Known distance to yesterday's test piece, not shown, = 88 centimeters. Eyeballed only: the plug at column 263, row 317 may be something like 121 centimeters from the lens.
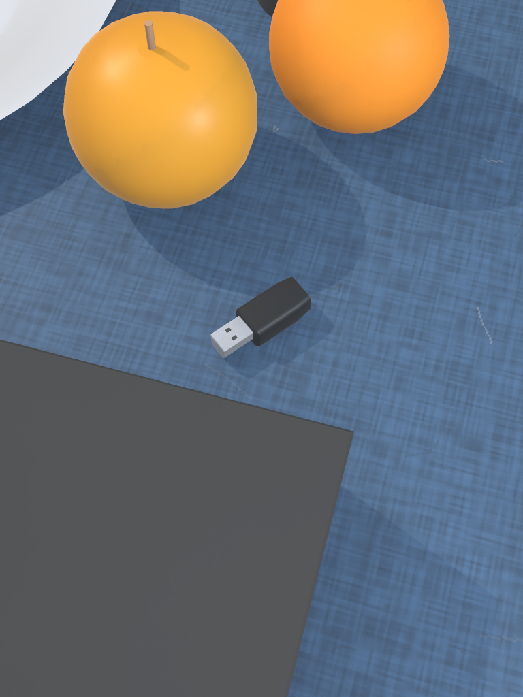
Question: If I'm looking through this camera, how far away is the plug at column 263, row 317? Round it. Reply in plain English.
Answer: Looks like 30 centimeters.

